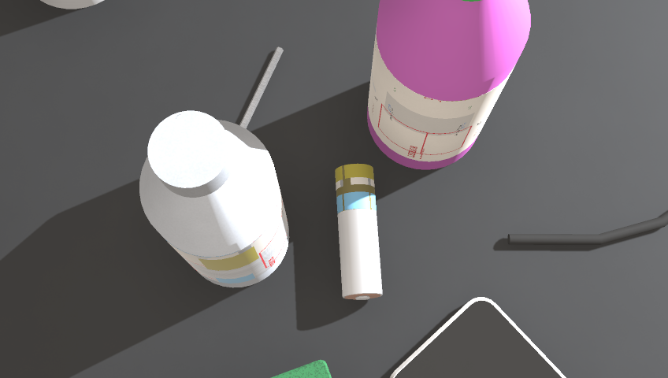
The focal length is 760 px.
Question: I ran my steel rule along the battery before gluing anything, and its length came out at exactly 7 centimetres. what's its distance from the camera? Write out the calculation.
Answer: Physical size: about 7.0 cm (your figure)
Edge pixels: (352, 163), (362, 299)
Apparent size = sqrt((362 - 352)^2 + (299 - 163)^2) = 136 px
Distance = focal length * physical size / apparent size = 760 * 7.0 / 136 = 39.1 cm
